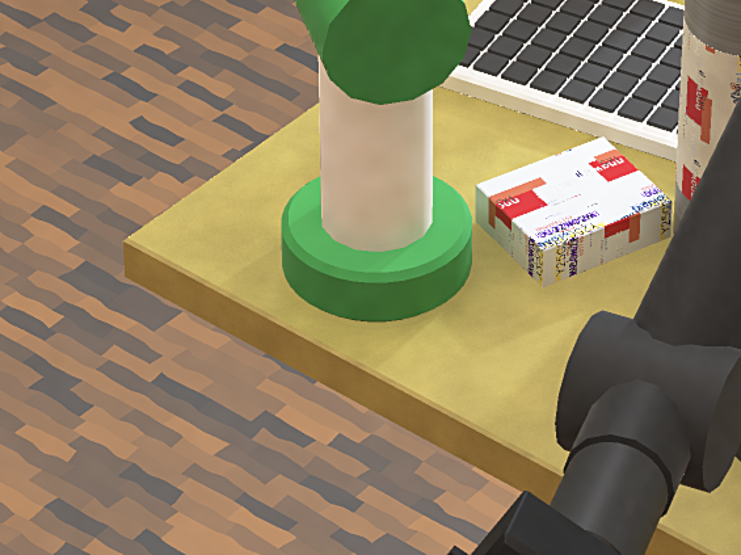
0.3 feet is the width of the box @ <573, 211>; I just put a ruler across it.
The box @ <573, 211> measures 0.3 feet across.
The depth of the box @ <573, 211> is 7.3 feet.
